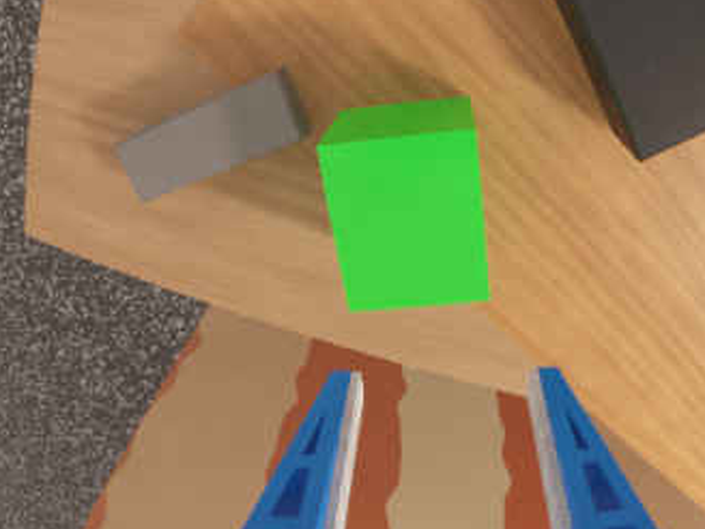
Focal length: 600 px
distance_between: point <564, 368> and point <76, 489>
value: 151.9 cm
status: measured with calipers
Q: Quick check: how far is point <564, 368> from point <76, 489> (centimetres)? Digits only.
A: 151.9
